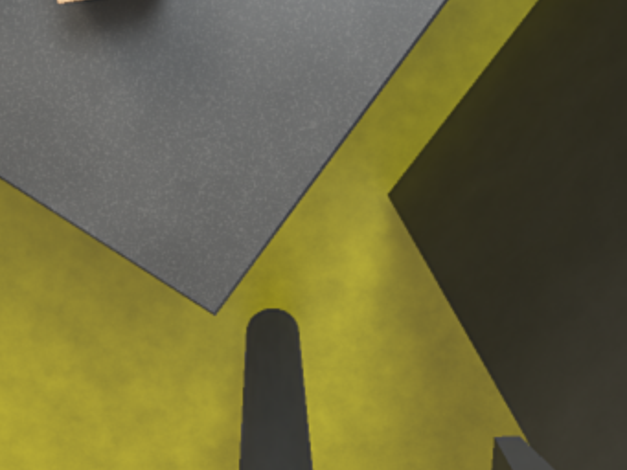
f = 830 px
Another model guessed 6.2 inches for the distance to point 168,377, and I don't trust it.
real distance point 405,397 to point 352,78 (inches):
44.7
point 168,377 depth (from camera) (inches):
55.3
